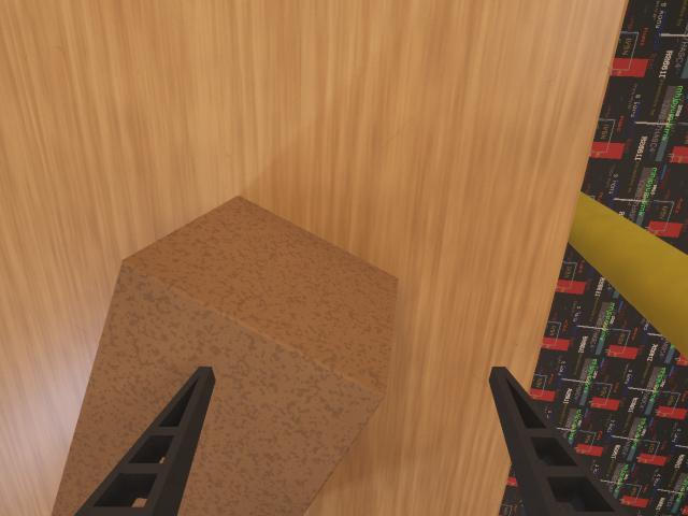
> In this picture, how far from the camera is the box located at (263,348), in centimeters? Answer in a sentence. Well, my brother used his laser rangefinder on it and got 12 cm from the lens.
Seen from the camera, the box located at (263,348) lies at a depth of 12 cm.
